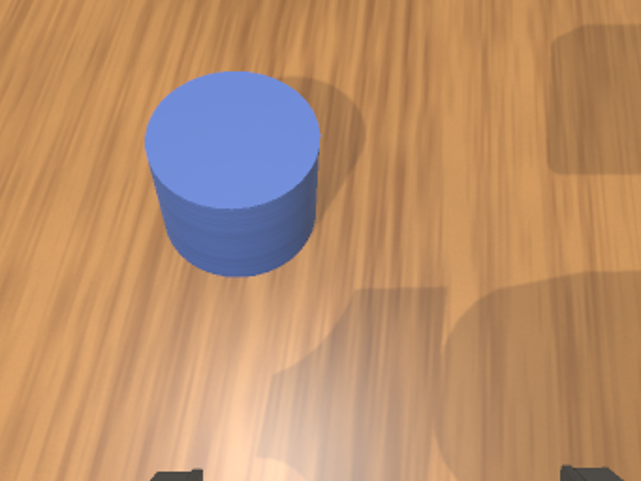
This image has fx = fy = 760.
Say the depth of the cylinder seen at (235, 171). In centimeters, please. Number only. 19.8
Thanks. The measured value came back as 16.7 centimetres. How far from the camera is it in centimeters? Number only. 16.7
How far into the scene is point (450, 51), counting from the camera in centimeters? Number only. 23.1
